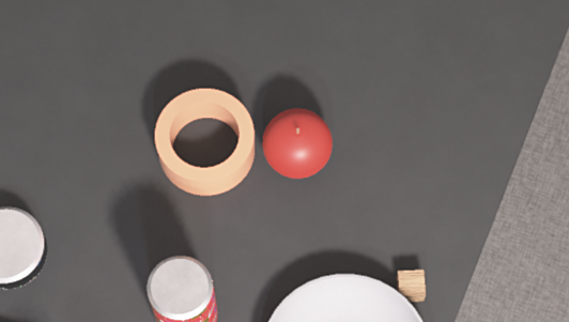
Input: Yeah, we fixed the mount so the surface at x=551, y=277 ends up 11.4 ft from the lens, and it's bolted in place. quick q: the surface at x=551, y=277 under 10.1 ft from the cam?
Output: No
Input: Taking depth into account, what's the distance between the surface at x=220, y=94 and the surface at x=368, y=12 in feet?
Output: 0.9
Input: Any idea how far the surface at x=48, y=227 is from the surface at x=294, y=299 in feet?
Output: 1.2
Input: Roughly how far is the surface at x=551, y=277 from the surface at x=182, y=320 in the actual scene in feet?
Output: 5.2
